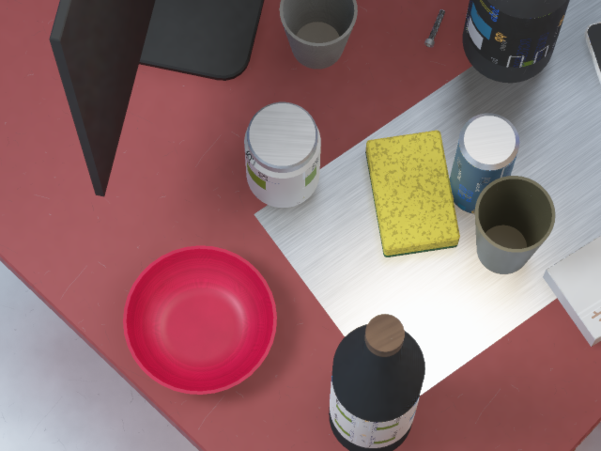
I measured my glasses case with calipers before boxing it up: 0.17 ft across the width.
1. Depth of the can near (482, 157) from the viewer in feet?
5.8 ft.
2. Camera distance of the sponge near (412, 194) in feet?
6.1 ft.
